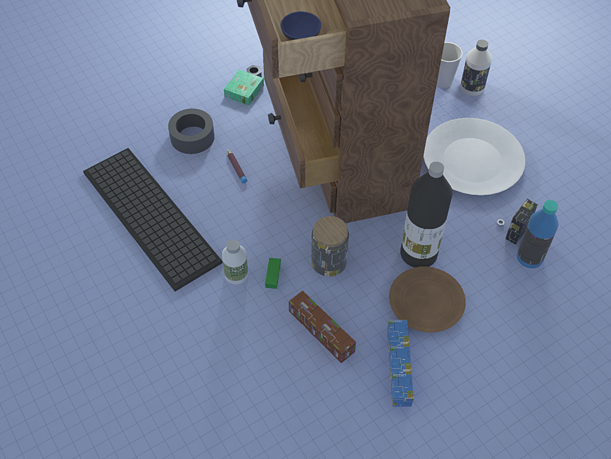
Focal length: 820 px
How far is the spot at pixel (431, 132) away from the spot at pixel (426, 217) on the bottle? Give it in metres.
0.44 meters
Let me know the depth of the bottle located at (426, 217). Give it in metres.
1.74 meters
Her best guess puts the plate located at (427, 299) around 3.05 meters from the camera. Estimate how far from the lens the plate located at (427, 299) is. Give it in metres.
1.85 meters
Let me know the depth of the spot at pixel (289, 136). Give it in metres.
1.85 meters
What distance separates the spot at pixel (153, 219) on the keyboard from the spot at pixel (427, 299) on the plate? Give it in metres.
0.67 meters
